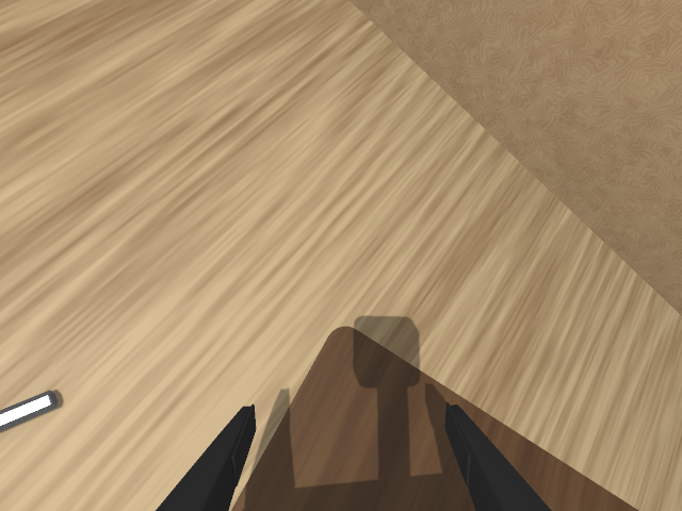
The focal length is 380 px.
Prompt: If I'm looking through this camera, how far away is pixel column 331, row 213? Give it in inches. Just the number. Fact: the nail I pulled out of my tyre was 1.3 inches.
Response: 9.3

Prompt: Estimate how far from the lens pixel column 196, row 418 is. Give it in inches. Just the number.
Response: 7.3

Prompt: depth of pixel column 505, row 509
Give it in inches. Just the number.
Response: 3.6

